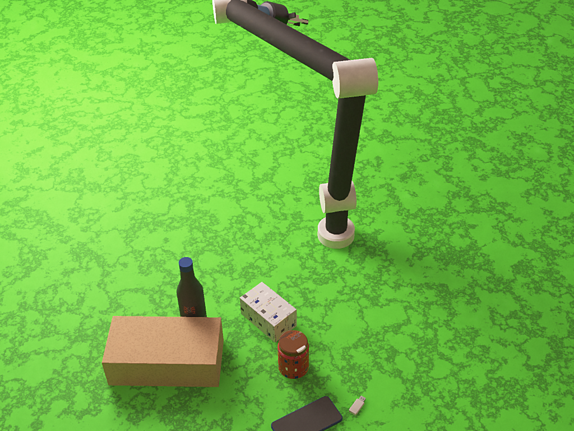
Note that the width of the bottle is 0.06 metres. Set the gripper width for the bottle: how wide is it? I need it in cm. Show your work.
Actual span ~ 6.0 cm, as given
Answer: 6.0 cm
